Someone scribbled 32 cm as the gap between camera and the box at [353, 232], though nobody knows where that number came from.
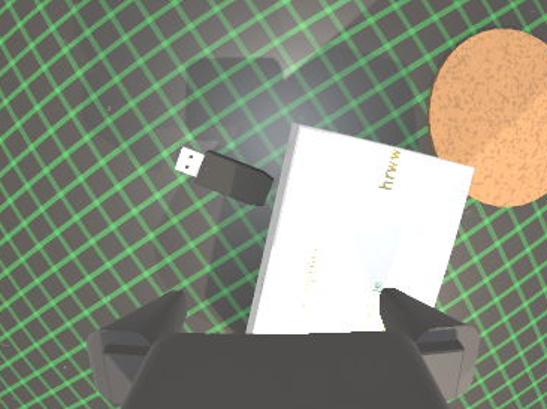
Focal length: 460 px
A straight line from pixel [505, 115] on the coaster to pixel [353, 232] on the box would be 12.4 cm long.
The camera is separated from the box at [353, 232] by 16.5 cm.
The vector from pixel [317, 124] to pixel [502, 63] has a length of 10.6 cm.
